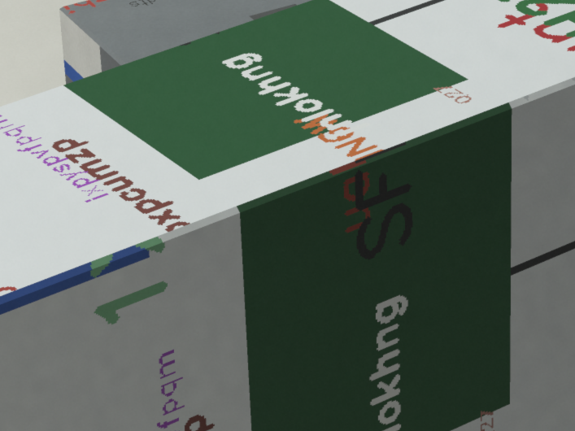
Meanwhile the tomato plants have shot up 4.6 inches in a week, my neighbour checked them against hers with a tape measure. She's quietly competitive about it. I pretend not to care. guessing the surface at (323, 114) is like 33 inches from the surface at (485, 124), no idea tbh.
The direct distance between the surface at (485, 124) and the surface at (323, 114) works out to 1 inch.
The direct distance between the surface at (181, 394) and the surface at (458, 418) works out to 2.3 inches.
